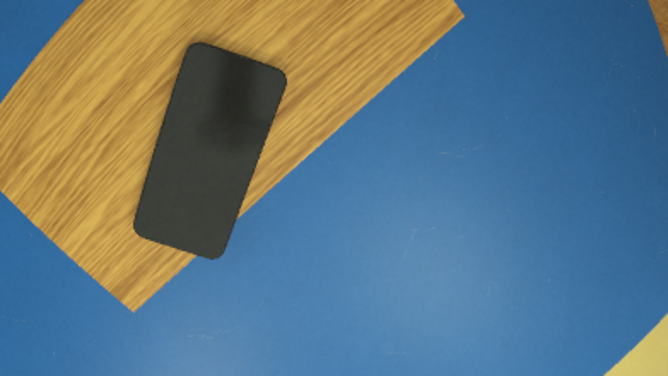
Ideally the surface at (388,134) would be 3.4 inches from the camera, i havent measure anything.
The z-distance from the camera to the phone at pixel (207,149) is 12.3 inches.
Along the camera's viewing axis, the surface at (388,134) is 13.7 inches out.
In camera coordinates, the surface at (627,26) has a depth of 14.6 inches.
